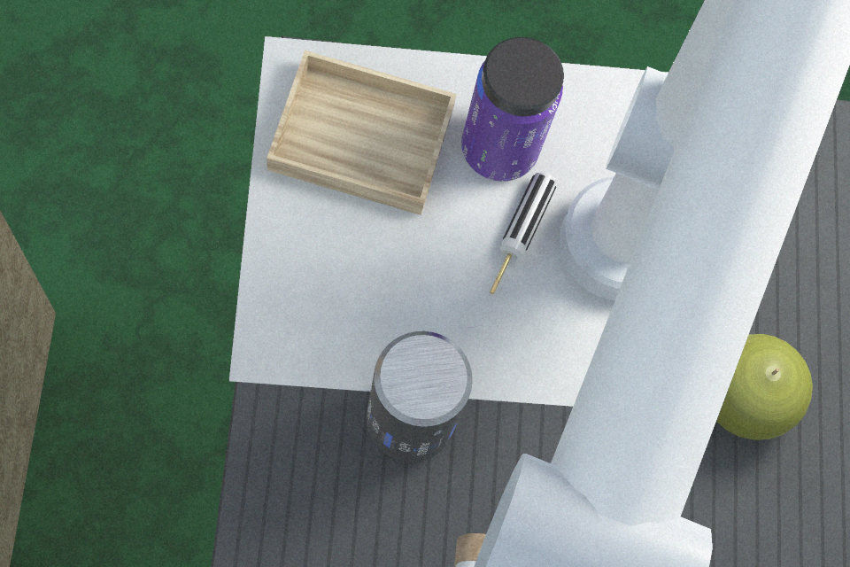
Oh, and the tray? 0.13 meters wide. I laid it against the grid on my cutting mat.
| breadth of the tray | 0.13 meters |
